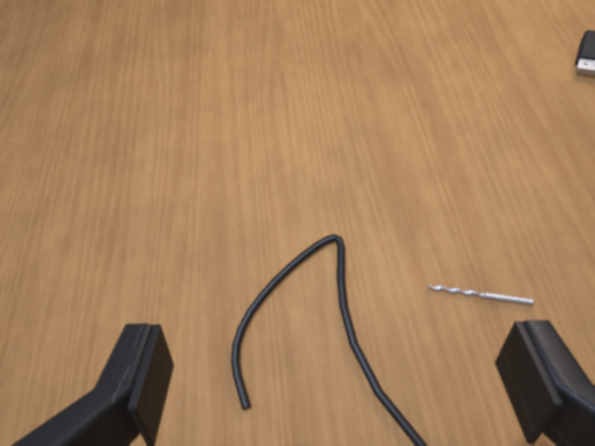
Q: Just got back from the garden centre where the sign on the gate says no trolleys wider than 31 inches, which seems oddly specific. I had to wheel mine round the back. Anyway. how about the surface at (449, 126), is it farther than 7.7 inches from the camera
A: yes
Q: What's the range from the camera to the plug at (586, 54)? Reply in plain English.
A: I'd say 11.4 inches.
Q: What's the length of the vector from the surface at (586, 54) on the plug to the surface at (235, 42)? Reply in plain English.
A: Around 10.6 inches.
